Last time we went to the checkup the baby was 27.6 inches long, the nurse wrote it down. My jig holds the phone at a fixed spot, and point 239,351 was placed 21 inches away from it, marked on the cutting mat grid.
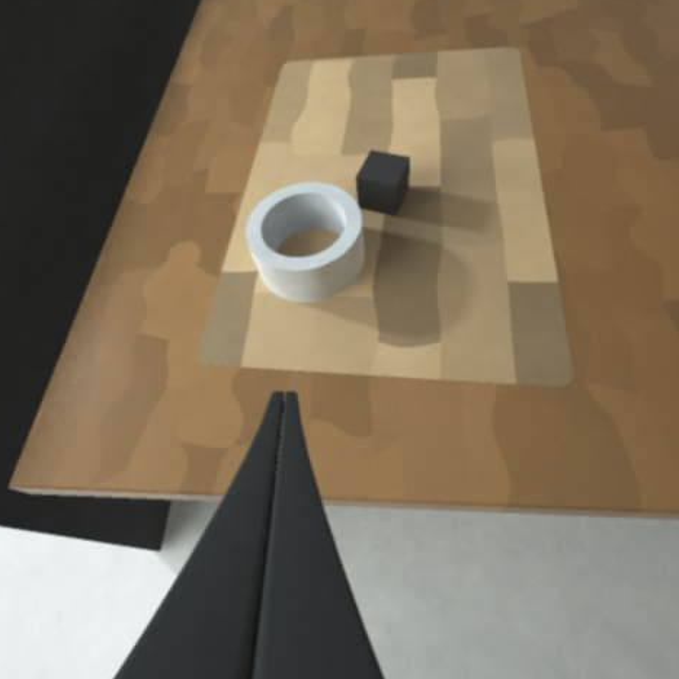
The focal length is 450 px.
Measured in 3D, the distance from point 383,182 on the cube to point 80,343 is 17.4 inches.
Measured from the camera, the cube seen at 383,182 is 22.3 inches away.
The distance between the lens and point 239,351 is 21 inches.
